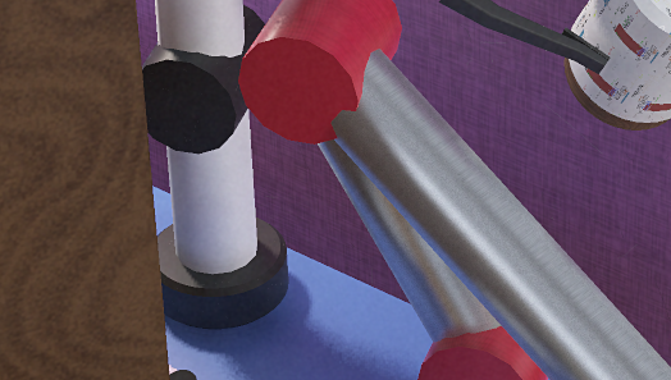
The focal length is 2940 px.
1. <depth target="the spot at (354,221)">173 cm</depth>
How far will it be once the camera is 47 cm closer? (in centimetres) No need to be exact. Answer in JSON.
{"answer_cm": 126}
